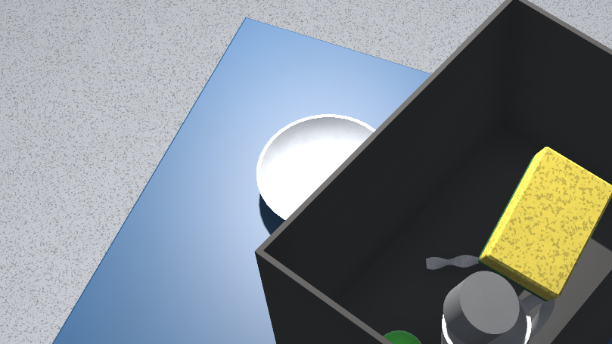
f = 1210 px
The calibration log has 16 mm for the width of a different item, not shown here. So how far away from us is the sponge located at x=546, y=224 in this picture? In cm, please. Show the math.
Real size ≈ 6.5 cm
Endpoints: (508, 203), (585, 245)
Size in the image = √((585 − 508)² + (245 − 203)²) = 88 px
Distance from the camera = focal length × real size / size in the image = 1210 × 6.5 / 88 = 89.4 cm
